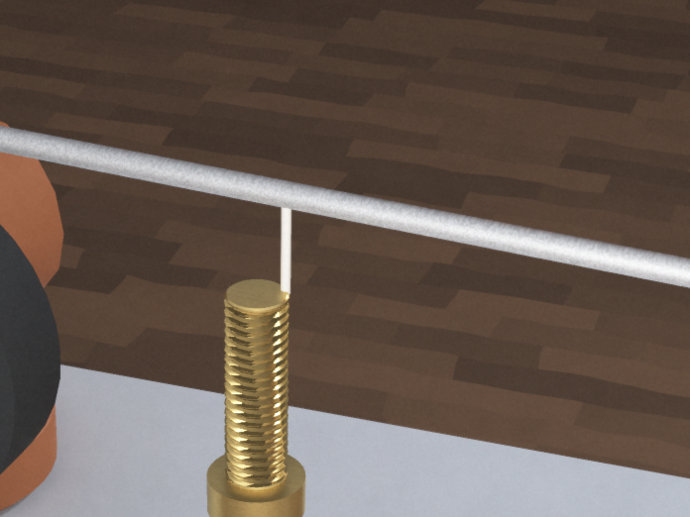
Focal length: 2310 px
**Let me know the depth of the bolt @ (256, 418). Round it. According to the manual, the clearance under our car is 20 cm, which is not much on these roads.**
About 56 cm from the camera.

